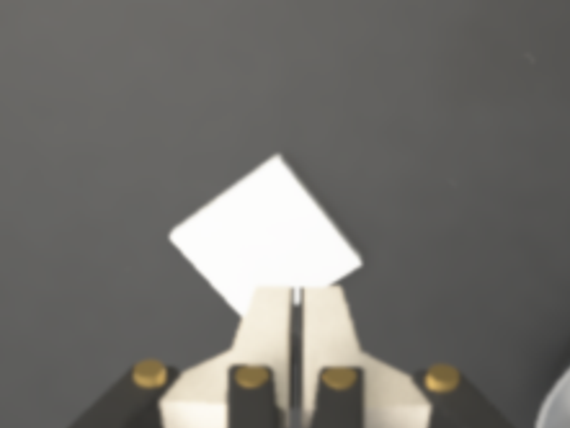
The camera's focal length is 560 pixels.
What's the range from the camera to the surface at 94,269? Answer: around 0.235 m
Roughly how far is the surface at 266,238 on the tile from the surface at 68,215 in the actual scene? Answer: around 0.085 m
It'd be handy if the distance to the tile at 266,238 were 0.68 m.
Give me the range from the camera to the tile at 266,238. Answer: around 0.217 m
